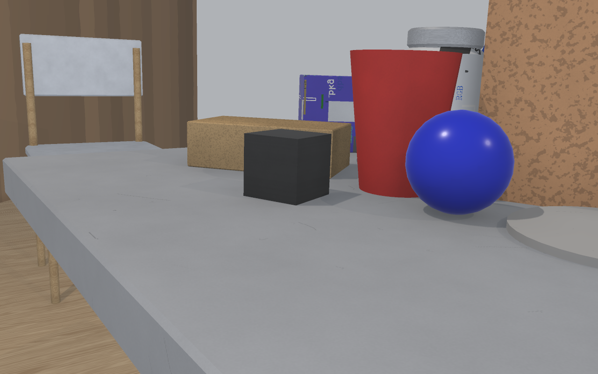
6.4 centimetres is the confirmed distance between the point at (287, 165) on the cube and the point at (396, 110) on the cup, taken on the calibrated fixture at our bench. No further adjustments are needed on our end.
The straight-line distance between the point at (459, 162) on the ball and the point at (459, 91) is 15.4 centimetres.
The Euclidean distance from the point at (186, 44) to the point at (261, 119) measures 422 centimetres.
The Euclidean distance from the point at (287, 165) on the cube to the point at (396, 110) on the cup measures 6.4 centimetres.
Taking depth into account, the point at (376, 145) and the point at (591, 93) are 10.6 centimetres apart.
